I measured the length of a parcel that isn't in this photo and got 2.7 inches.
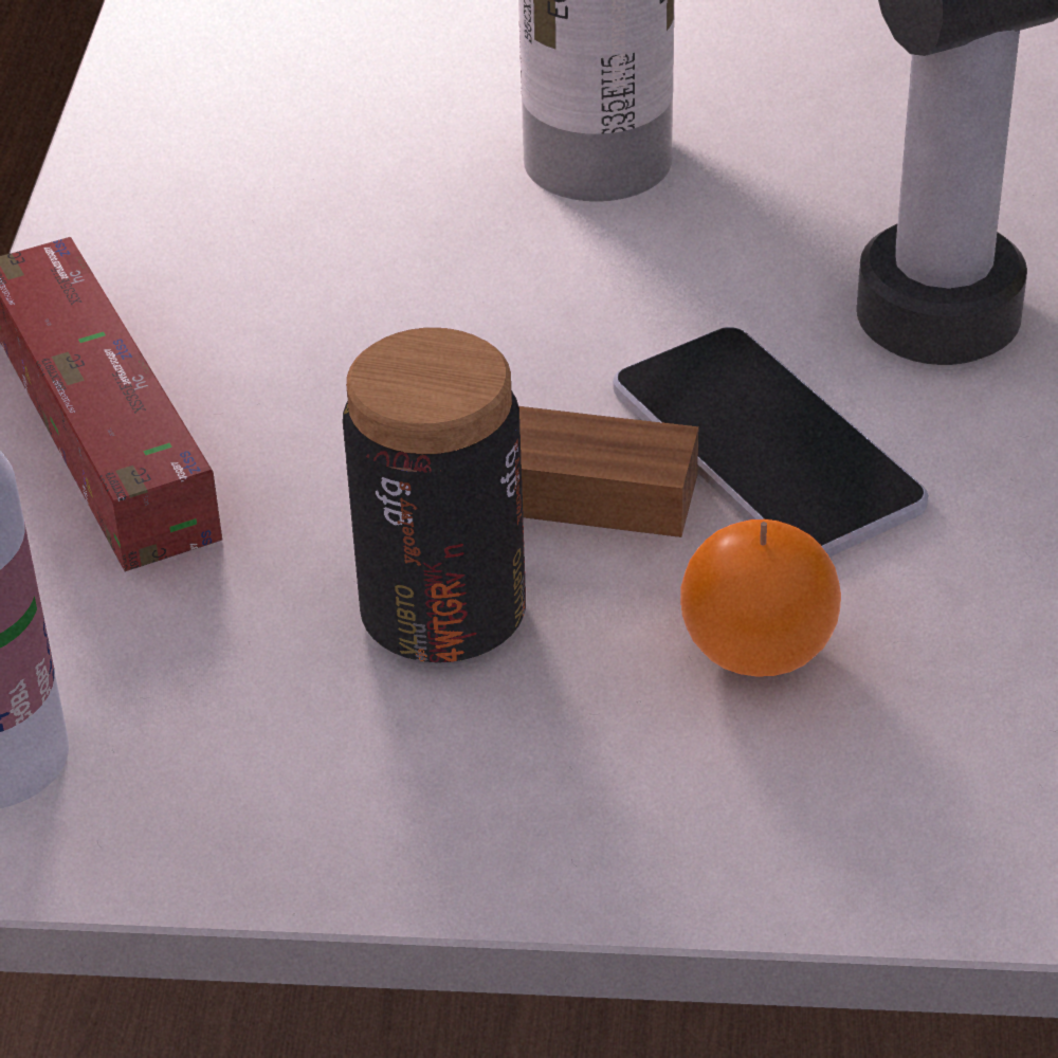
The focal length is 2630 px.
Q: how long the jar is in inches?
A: 5.4
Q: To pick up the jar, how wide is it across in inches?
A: 2.7
